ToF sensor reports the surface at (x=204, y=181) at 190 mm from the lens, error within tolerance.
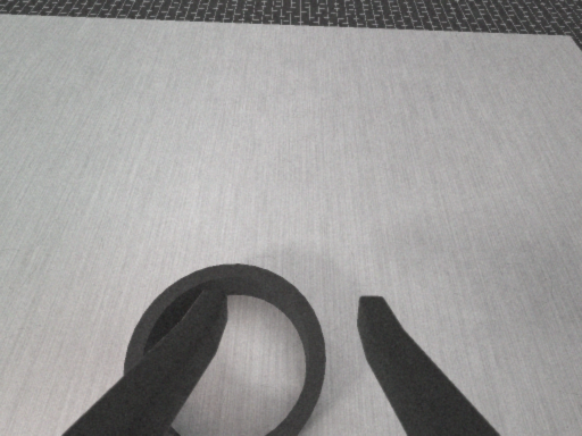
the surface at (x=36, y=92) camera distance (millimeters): 225
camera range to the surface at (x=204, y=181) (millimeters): 190
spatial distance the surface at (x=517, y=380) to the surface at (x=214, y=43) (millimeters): 262
